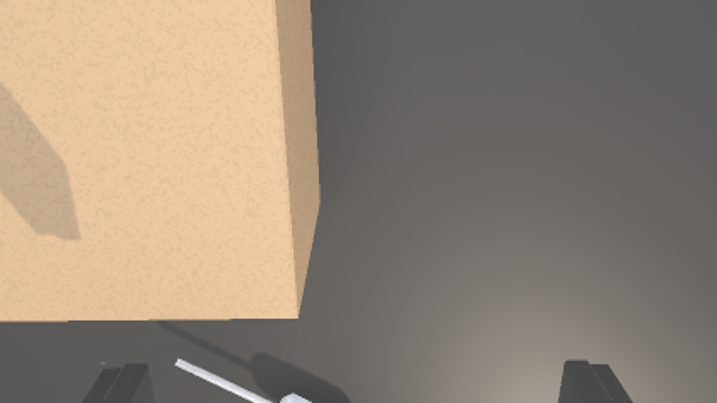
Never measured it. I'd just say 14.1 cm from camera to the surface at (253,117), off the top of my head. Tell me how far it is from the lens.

13 cm

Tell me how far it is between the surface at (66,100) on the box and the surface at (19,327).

17.8 cm

